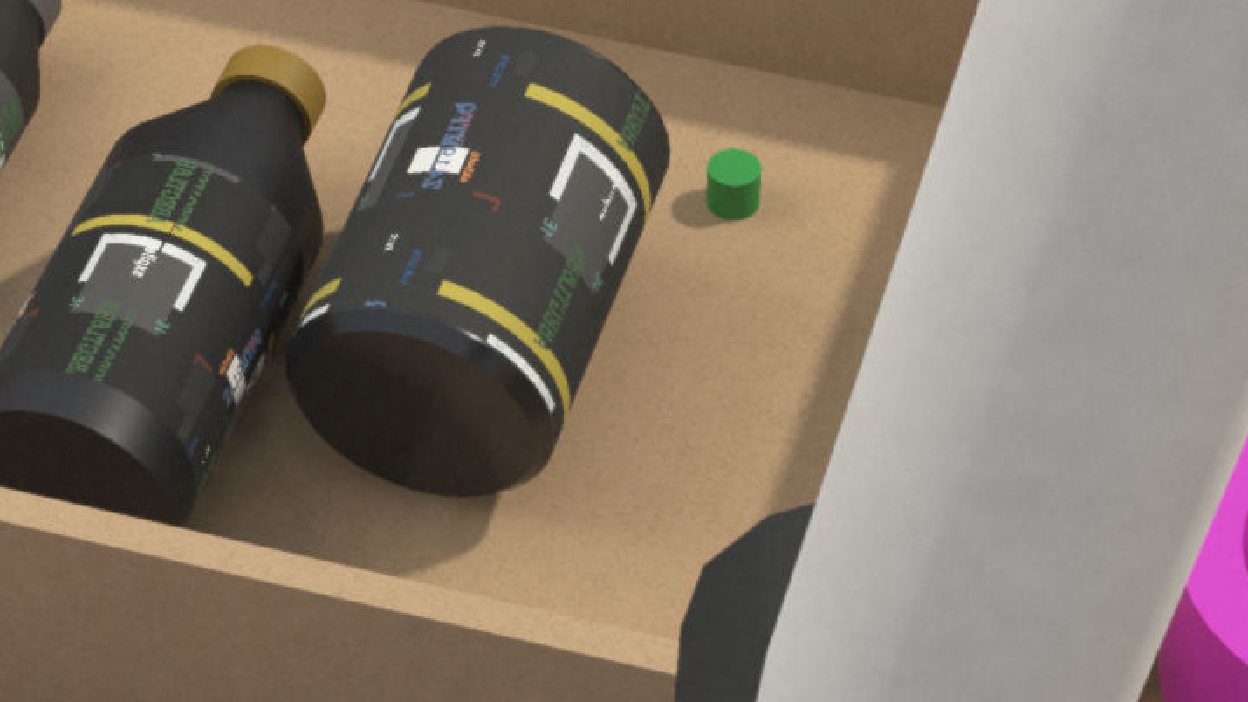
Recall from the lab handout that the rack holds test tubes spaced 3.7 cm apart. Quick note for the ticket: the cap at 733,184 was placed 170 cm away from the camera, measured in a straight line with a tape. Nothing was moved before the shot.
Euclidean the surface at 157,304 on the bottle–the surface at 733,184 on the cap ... 24.8 cm
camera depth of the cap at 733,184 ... 170 cm
